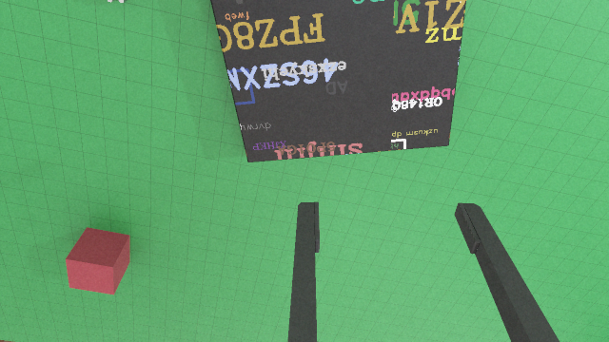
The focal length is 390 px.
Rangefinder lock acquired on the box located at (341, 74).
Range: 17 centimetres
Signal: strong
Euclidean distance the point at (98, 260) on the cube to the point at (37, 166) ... 6.4 centimetres
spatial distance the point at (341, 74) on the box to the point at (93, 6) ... 11.3 centimetres
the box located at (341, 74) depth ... 17 centimetres
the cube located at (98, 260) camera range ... 23.4 centimetres
